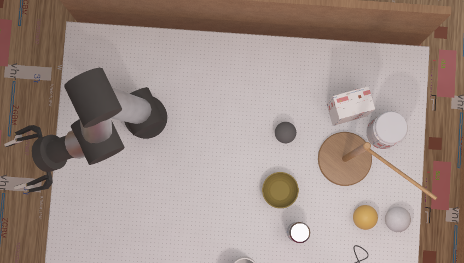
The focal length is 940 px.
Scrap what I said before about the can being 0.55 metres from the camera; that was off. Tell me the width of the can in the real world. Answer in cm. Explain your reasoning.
Depth ≈ 234.9 cm
Endpoints: (286, 232), (309, 232)
Size in the image = 309 - 286 = 23 px
Actual size = depth · size in the image / focal length = 234.9 · 23 / 940 = 5.7 cm
